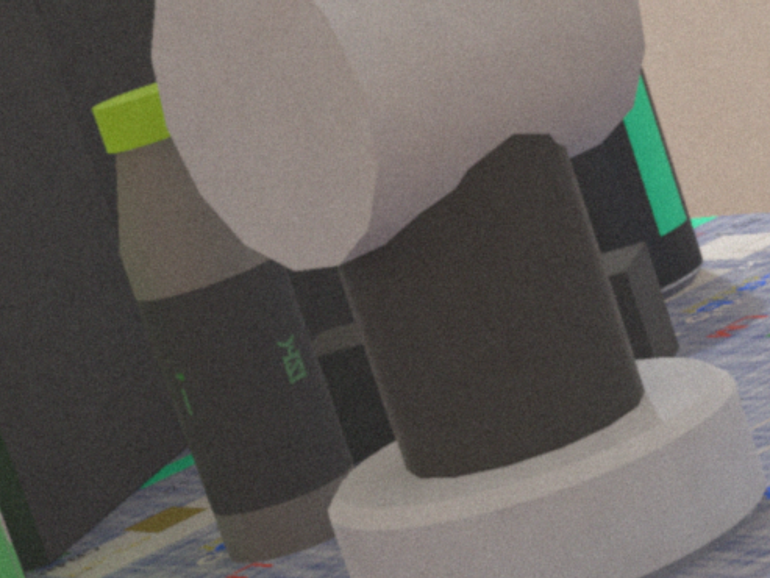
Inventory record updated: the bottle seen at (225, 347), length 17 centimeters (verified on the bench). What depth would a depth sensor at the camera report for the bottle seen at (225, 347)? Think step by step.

Actual size ≈ 17.0 cm, as given
Opposite edges: (140, 89), (305, 548)
Apparent size = √((305 - 140)² + (548 - 89)²) = 488 px
Focal length ≈ 3100 px
Distance = focal length × actual size / apparent size = 3100 × 17.0 / 488 = 108.0 cm
